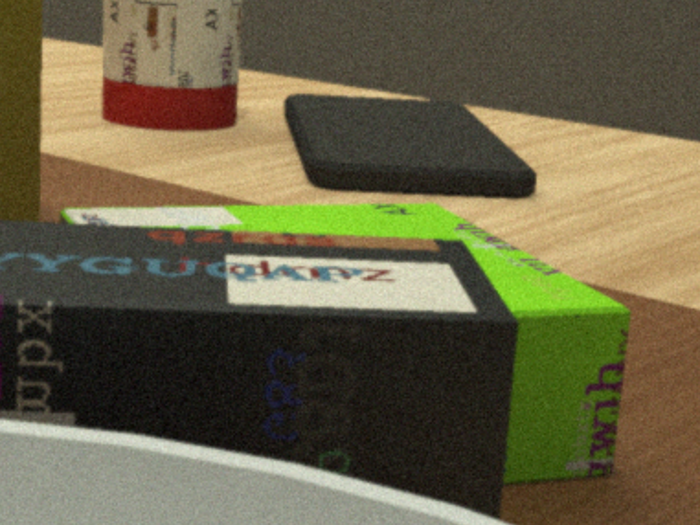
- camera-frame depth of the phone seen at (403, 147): 496 millimeters
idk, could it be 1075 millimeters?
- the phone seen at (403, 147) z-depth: 496 millimeters
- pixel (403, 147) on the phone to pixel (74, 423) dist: 326 millimeters
